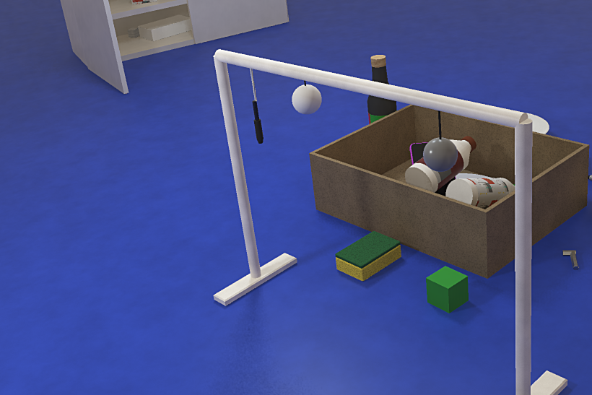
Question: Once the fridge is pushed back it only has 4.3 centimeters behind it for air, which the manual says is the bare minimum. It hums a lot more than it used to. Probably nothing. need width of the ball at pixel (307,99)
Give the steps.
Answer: Distance from the camera ~ 105.1 cm
Edge pixels: (293, 106), (319, 93)
Apparent span = sqrt((319 - 293)**2 + (106 - 93)**2) = 29 px
Focal length ~ 800 px
True span = distance from the camera * apparent span / focal length = 105.1 * 29 / 800 = 3.8 cm
